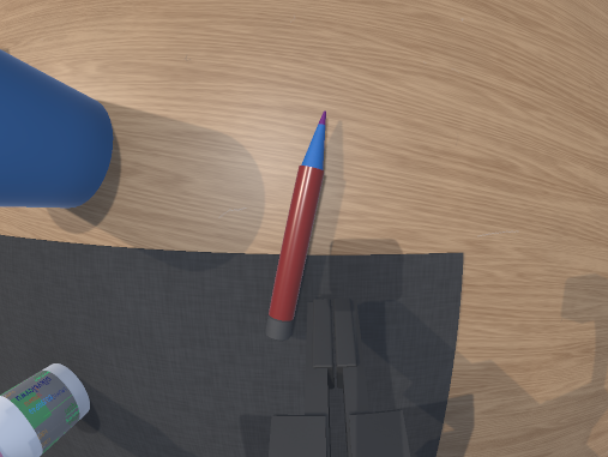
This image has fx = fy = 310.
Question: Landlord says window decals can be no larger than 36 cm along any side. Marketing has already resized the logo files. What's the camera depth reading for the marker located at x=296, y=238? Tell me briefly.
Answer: Depth: 15.2 cm.

